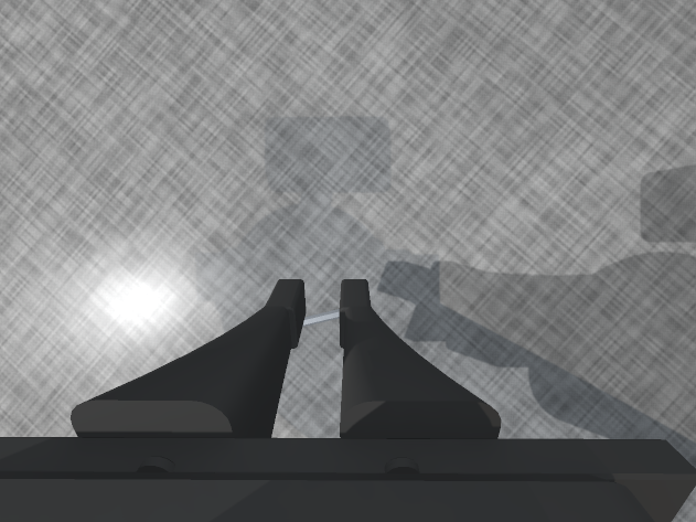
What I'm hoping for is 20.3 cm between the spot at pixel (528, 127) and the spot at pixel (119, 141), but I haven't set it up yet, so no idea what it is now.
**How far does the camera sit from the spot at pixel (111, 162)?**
16 cm

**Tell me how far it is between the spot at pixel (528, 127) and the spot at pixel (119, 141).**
21 cm

